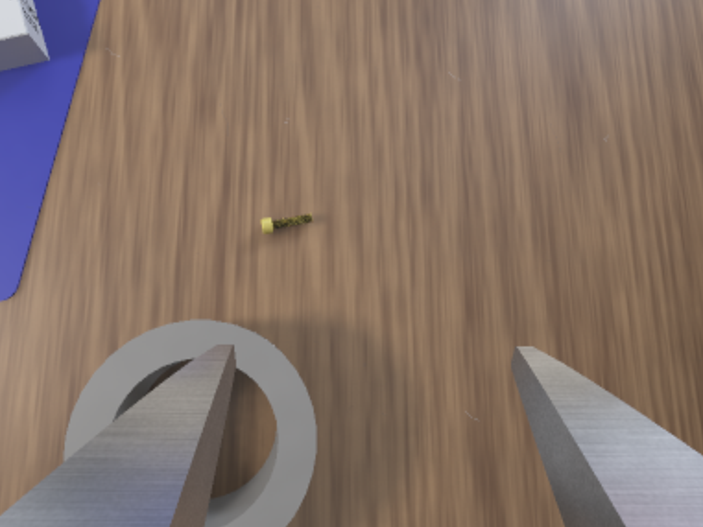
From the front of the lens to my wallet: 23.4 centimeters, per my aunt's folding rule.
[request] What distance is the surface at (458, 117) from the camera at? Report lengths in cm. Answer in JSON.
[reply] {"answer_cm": 32.2}
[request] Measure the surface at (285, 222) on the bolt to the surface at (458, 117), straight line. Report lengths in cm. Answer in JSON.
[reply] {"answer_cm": 13.8}
